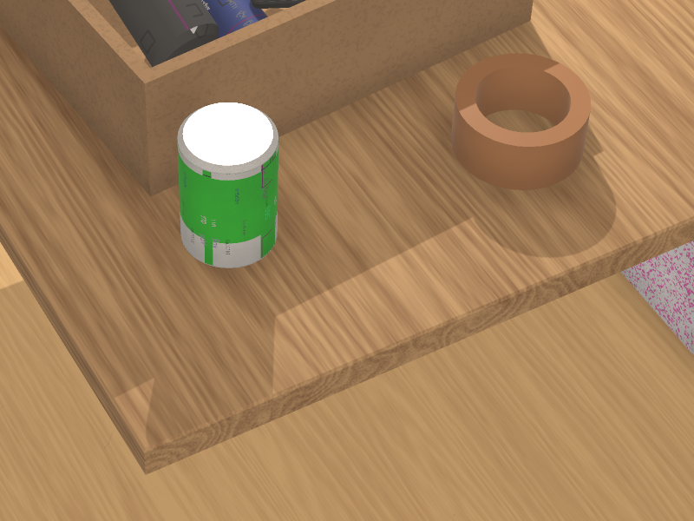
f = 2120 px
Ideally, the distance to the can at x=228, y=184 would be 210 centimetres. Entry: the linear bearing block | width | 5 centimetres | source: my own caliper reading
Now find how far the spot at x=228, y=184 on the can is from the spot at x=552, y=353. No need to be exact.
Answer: 92 centimetres.
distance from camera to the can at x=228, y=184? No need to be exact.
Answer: 153 centimetres.
